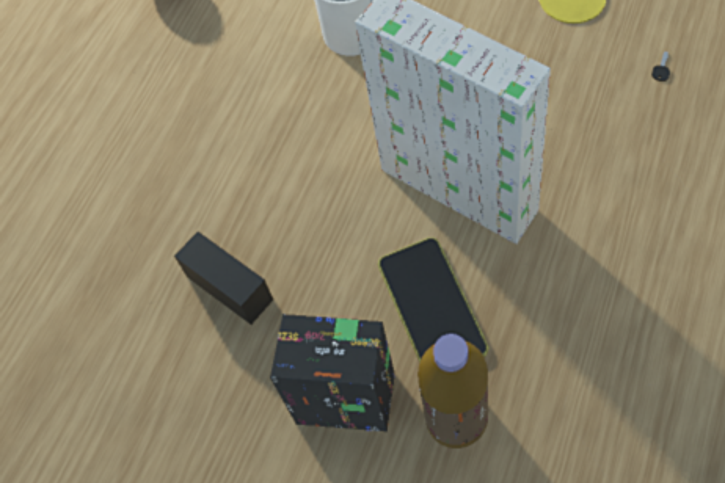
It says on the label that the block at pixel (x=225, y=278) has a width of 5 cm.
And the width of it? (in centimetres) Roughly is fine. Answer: 5 cm, as you mentioned.
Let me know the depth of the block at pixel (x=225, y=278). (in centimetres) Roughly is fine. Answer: It's 131 cm away.
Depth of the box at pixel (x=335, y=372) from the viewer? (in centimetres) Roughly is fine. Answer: It's 113 cm away.
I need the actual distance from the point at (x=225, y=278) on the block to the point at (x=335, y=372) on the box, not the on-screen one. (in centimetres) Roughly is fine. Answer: I get 25 cm.
